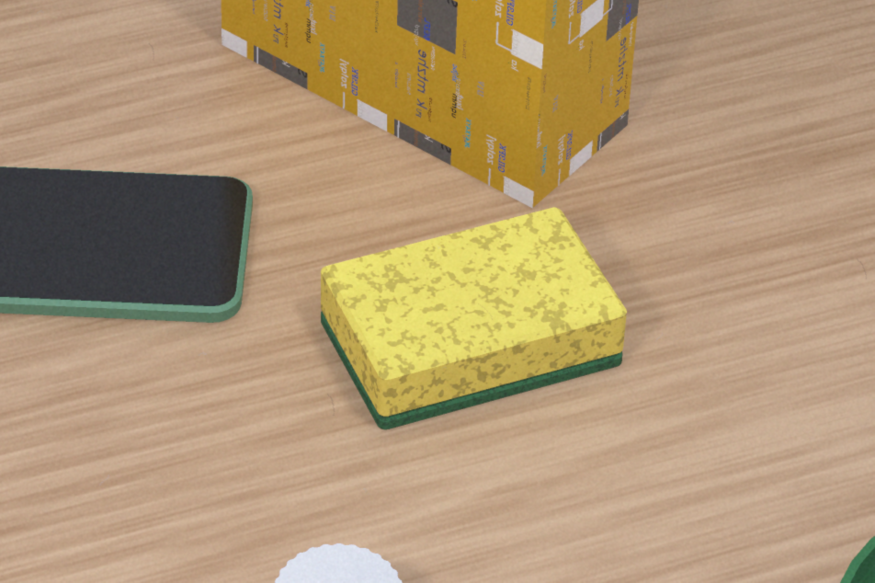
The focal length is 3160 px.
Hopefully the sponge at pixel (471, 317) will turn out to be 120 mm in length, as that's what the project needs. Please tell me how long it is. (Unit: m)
0.102

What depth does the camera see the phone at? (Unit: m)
1.199

